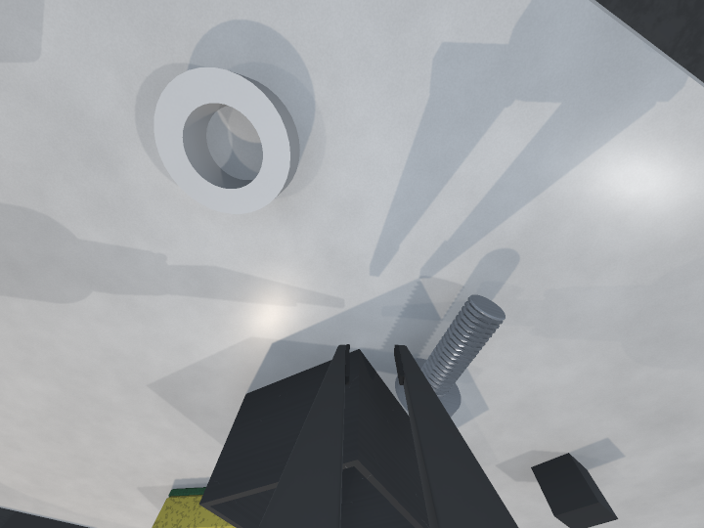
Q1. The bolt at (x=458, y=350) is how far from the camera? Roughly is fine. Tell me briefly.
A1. Looks like 0.15 meters.

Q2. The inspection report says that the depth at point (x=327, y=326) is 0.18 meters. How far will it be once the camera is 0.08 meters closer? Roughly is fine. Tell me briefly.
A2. That would be 0.1 meters.

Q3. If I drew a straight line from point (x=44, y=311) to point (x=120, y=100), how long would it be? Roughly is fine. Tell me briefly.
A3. Straight line: 0.15 meters.

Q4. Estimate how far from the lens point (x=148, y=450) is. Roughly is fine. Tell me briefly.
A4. 0.25 meters.

